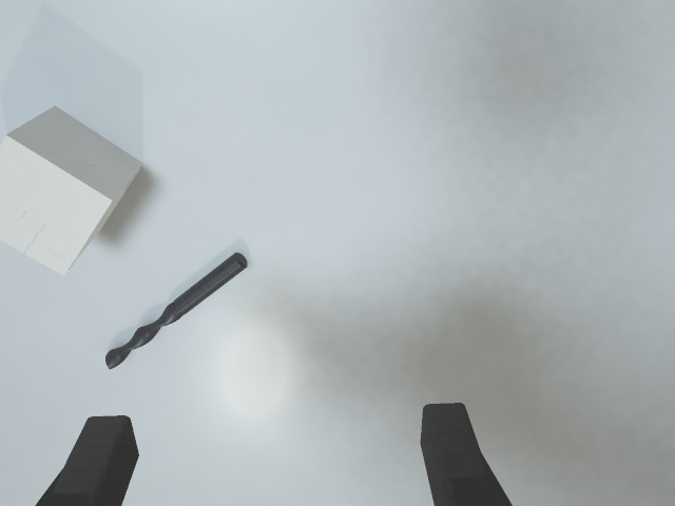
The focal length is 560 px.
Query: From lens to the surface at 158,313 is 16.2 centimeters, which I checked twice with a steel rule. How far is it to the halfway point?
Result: 8.1 centimeters
